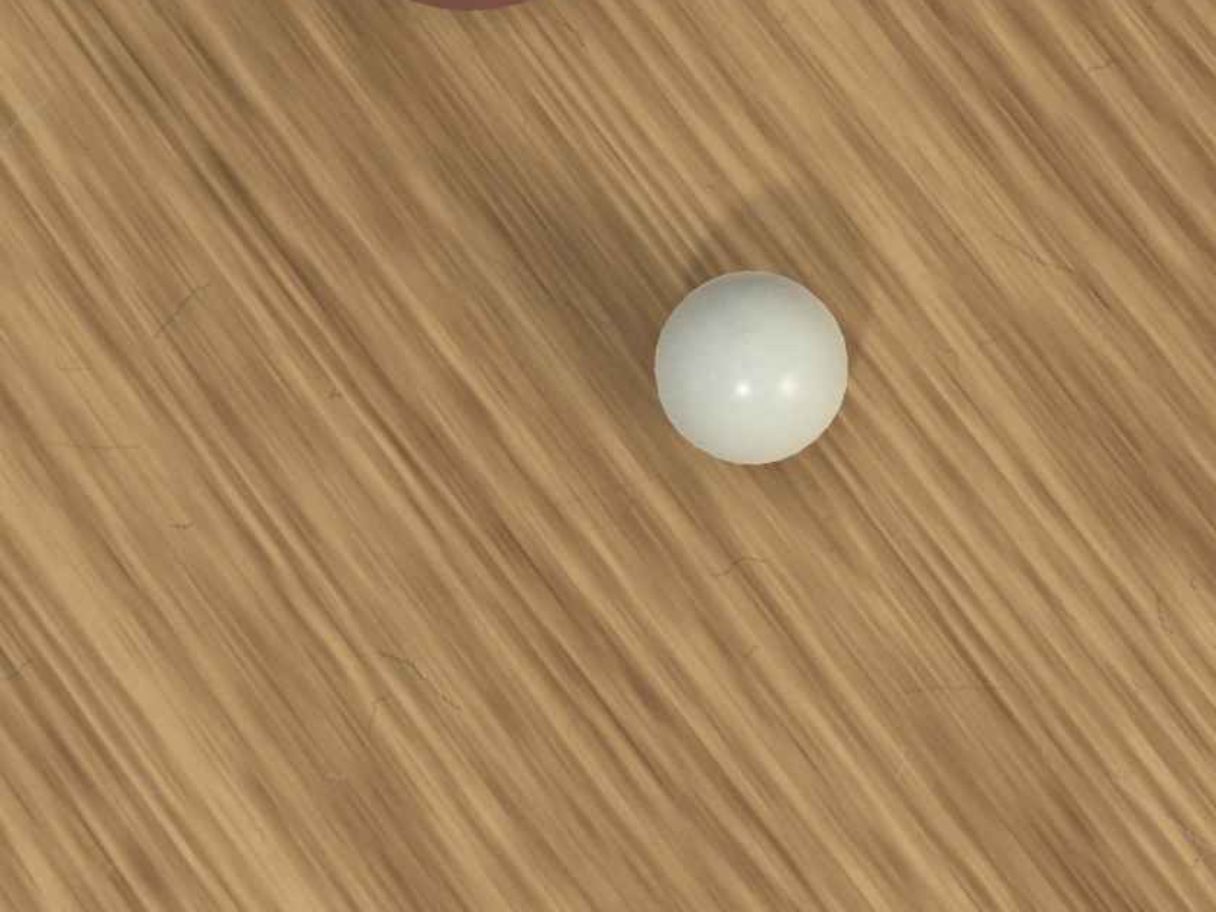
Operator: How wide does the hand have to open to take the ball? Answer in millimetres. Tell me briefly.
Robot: 42 millimeters, roughly.
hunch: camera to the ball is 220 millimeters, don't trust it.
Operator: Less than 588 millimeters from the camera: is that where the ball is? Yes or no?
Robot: no
